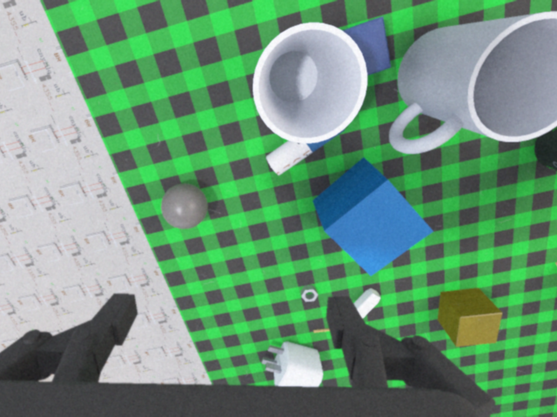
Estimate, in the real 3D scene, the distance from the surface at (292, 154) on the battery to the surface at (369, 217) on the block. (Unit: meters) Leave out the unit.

0.084

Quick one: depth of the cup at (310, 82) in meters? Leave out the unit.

0.288

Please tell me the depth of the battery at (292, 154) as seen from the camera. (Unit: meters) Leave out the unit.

0.295

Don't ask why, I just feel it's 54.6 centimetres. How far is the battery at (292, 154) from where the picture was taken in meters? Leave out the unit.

0.295

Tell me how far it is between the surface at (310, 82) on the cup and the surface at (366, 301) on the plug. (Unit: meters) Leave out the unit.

0.239

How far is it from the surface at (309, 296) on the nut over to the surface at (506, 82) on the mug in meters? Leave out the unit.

0.265

